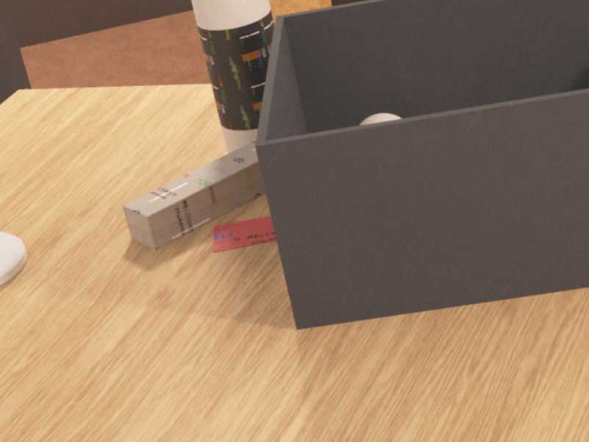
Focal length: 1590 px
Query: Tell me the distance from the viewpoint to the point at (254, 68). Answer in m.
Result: 1.59 m.
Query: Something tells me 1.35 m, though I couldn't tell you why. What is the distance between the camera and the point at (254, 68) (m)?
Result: 1.59 m.
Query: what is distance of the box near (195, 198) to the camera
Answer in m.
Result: 1.52 m.
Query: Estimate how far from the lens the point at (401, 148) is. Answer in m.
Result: 1.25 m.
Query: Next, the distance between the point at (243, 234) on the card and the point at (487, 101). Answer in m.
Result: 0.27 m.
